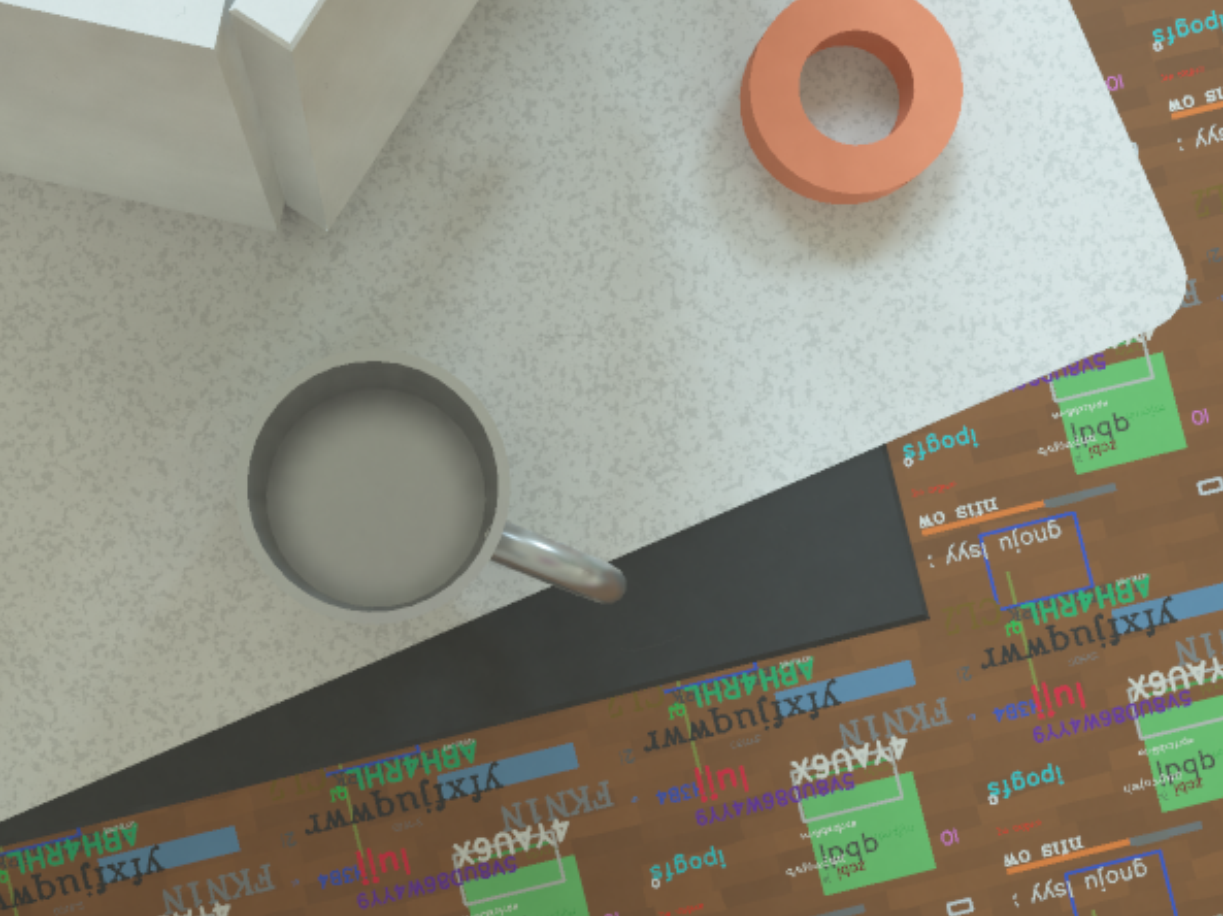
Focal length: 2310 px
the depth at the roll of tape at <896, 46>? 640 mm
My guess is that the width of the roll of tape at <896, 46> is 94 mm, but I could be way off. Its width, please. 62 mm
